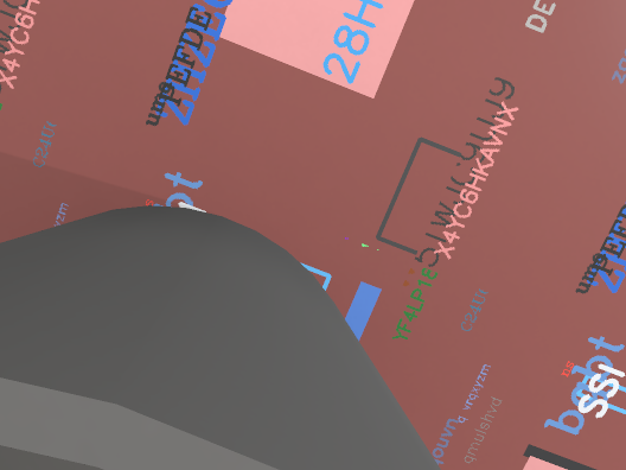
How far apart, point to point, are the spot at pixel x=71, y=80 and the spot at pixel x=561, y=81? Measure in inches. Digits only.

3

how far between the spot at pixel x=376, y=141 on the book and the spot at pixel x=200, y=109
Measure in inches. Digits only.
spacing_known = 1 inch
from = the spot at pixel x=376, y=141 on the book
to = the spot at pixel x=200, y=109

1

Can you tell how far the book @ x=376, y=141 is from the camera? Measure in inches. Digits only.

5

